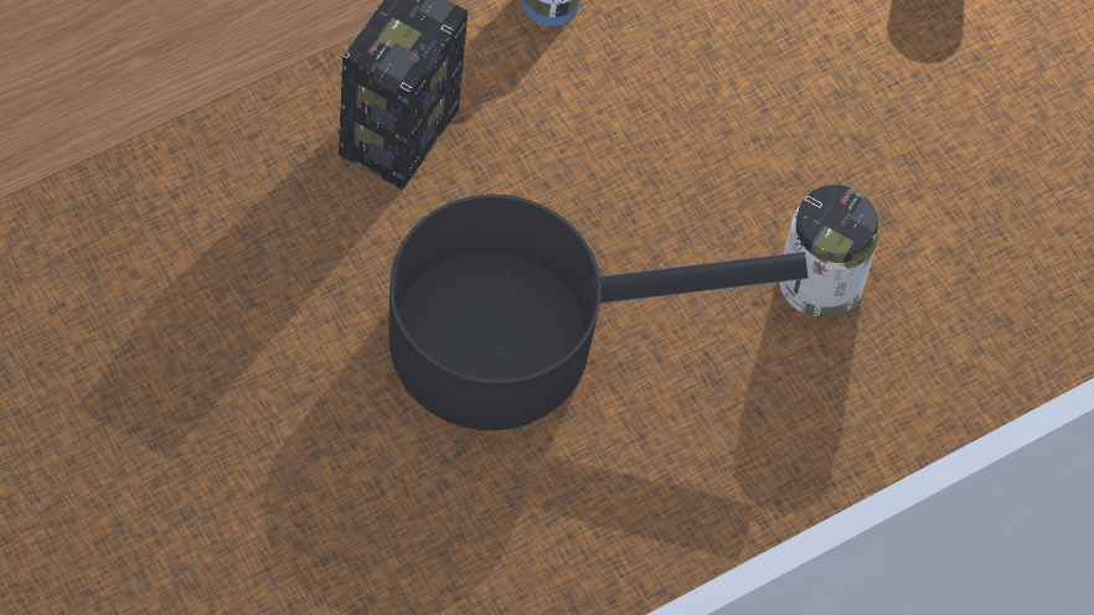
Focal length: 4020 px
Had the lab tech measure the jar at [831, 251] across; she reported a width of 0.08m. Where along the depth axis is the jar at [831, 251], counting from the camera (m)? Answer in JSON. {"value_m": 3.73}
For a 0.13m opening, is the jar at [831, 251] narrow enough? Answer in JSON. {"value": true}
